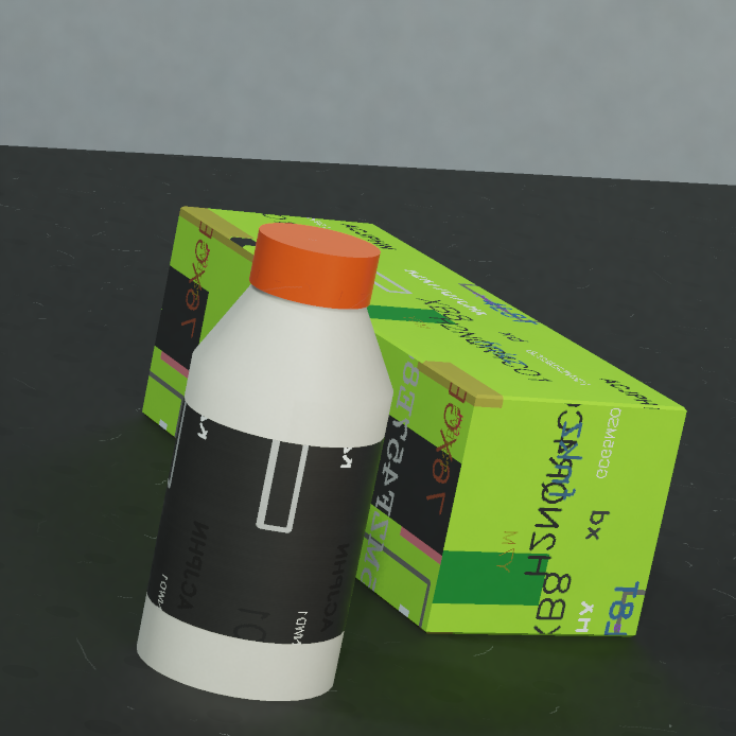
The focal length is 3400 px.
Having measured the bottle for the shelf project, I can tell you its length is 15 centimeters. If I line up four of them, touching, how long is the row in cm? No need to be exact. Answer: 60 centimeters
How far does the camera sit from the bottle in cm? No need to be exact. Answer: 106 centimeters
